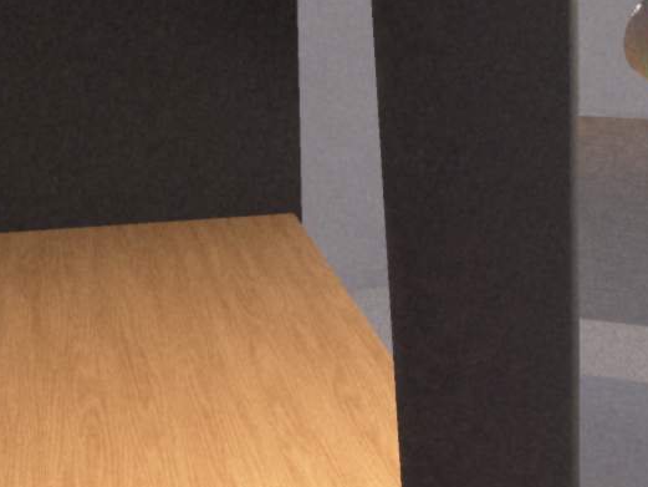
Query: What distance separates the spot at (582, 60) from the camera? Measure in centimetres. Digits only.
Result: 423.4
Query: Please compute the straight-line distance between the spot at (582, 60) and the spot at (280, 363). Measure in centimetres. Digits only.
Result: 291.6
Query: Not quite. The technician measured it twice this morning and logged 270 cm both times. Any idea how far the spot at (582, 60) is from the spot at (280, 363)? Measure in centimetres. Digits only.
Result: 270
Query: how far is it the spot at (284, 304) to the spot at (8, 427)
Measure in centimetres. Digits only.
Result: 39.3
